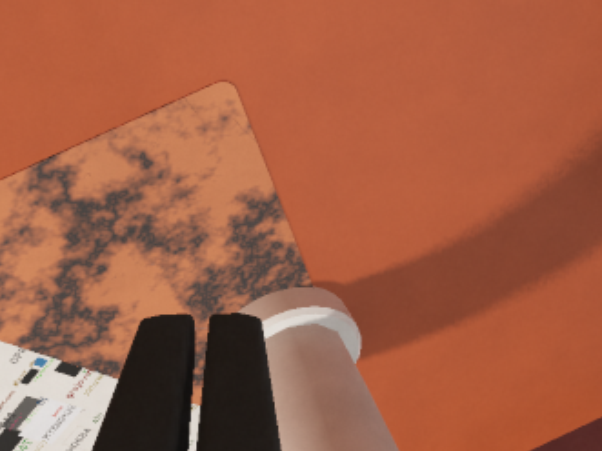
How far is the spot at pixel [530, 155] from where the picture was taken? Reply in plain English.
It's 23 in away.
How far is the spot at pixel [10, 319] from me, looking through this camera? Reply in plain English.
Close to 20.4 in.
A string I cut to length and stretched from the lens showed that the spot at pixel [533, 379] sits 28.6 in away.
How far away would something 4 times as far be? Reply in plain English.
It works out to 114.4 in.
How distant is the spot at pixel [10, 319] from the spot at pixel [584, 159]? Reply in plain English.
13.6 in
